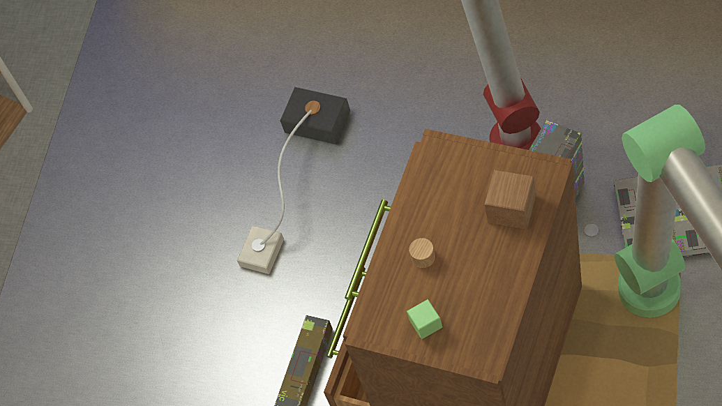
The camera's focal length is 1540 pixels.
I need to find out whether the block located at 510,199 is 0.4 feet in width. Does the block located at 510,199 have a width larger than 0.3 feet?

No

